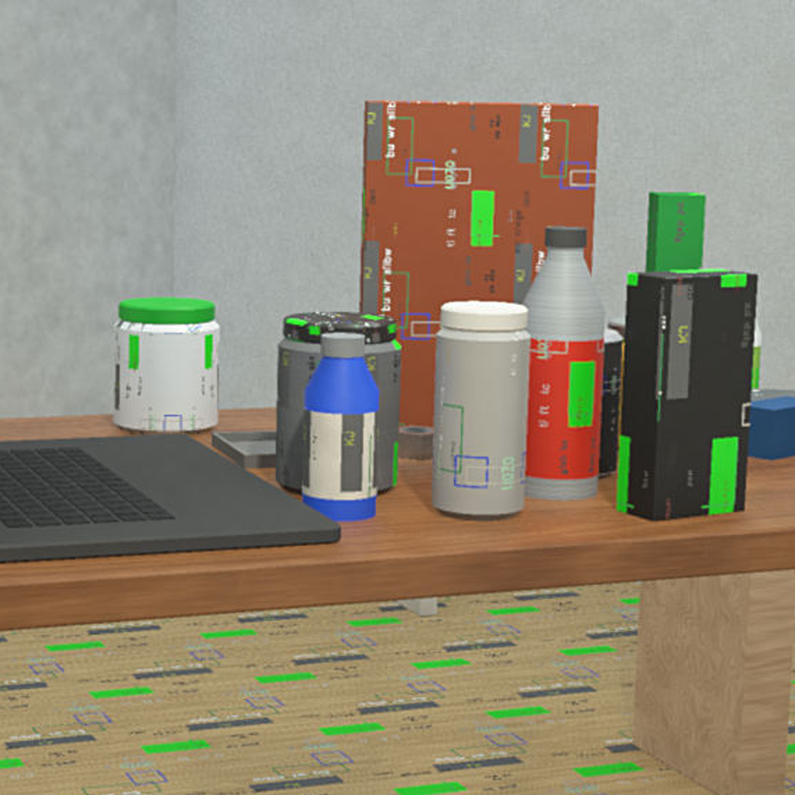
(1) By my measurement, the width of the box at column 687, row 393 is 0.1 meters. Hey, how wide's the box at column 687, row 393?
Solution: 0.1 meters
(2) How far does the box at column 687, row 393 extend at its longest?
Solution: 0.2 meters.
